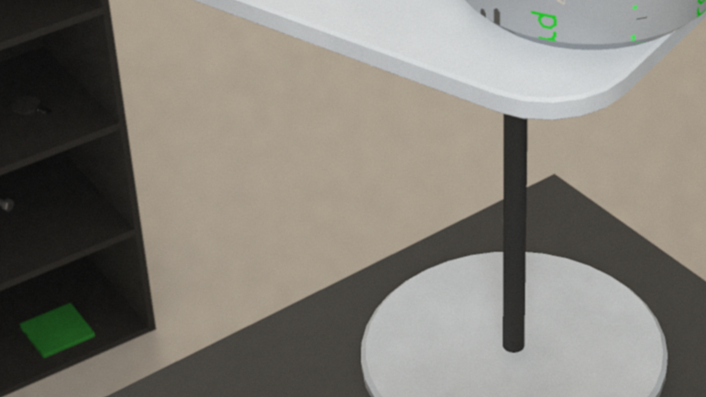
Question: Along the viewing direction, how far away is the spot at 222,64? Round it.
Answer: 2.49 meters, roughly.

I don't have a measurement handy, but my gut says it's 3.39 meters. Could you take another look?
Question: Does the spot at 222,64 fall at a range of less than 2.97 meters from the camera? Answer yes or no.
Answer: Yes.

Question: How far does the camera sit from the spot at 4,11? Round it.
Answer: Estimated at 1.8 meters.

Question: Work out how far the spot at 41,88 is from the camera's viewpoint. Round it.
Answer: Roughly 1.94 meters.

